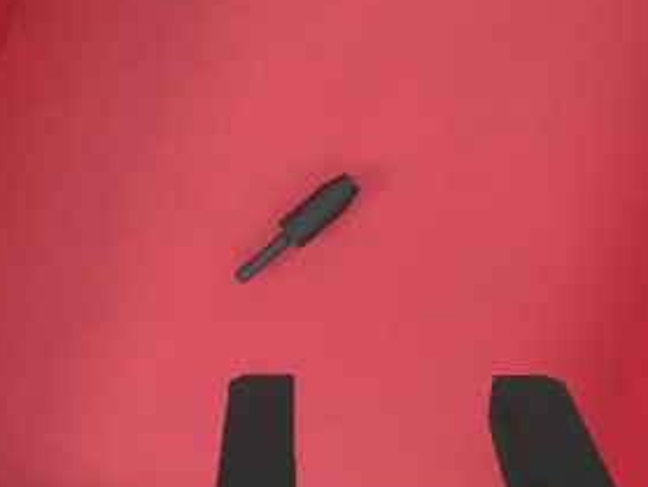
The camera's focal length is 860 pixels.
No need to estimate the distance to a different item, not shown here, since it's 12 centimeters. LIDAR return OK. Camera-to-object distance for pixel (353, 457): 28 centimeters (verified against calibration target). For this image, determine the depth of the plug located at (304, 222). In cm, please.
26.8 cm
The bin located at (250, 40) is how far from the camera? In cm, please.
27.8 cm
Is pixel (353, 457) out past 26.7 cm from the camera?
yes
